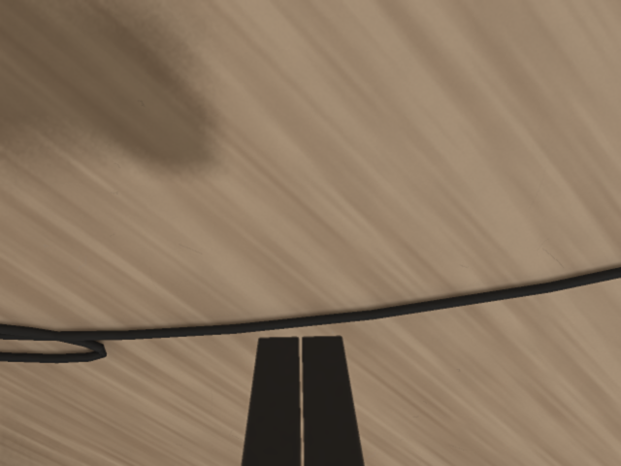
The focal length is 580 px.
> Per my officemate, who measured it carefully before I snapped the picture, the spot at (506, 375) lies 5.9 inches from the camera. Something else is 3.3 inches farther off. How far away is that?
That would be 9.2 inches.
